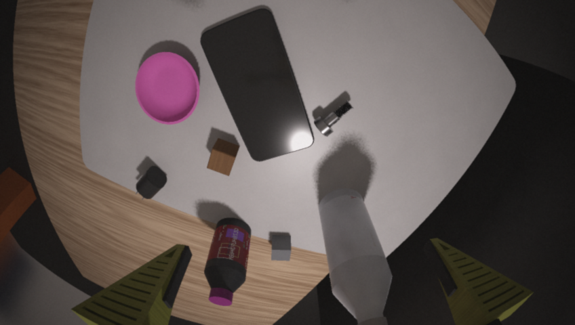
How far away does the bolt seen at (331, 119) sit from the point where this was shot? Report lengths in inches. 9.1 in
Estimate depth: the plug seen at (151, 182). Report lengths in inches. 9.9 in
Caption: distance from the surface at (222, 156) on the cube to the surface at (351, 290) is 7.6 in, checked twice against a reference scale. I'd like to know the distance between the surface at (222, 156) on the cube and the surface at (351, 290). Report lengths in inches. 7.6 in
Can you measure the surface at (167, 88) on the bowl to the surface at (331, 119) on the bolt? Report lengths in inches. 7.3 in
